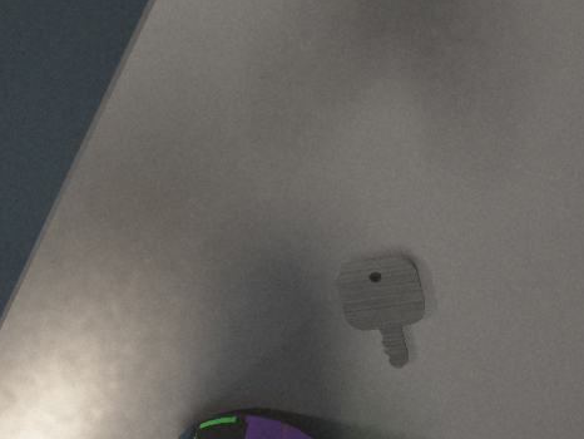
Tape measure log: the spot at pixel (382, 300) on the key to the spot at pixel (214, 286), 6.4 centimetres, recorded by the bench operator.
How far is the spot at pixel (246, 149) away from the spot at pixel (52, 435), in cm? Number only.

18.1

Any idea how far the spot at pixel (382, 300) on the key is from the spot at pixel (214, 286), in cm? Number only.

6.4

